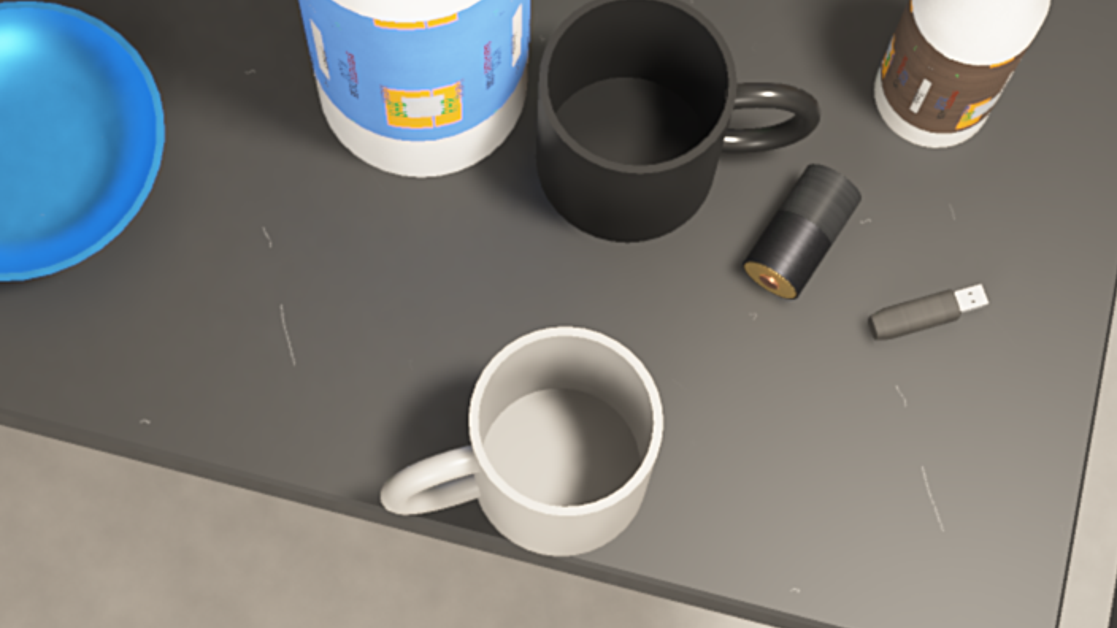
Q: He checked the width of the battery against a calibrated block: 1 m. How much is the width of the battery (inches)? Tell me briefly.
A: About 1 inch, going by the photo. Is 1 m a typo?
